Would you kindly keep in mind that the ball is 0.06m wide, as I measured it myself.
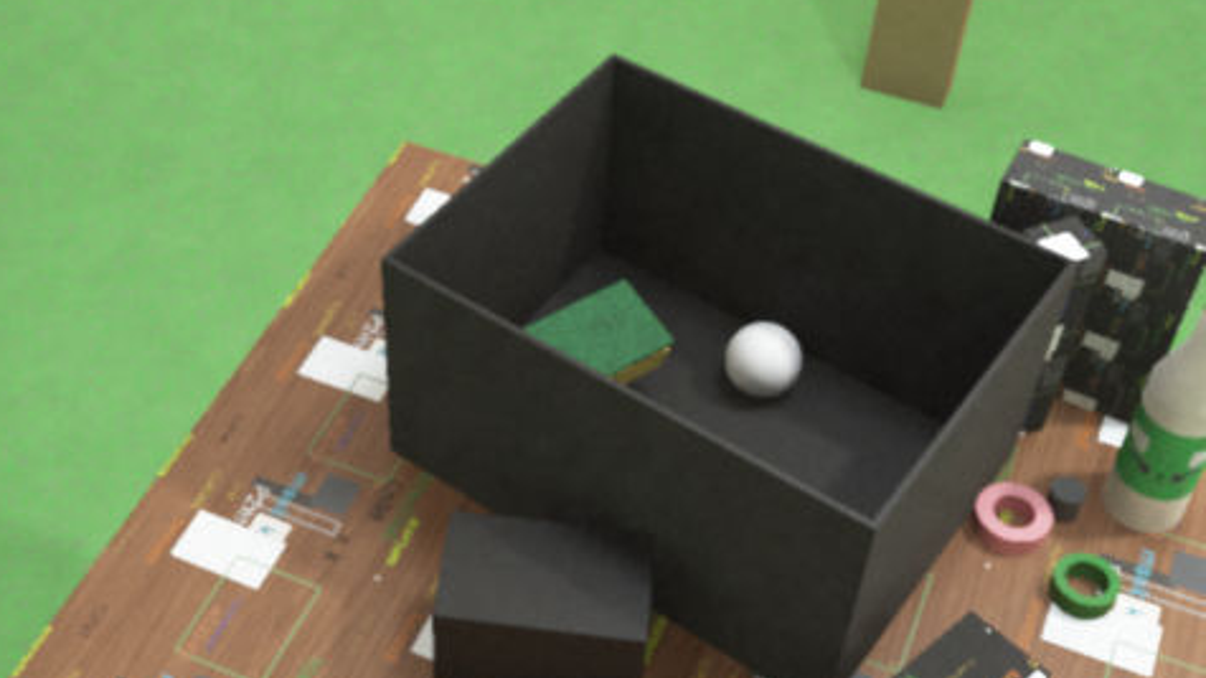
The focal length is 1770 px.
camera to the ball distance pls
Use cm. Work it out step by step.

Actual size = 6.0 cm (as stated)
Opposite edges: (727, 359), (801, 359)
Size in the image = 801 - 727 = 74 px
Distance from the camera = focal length × actual size / size in the image = 1770 × 6.0 / 74 = 143.5 cm
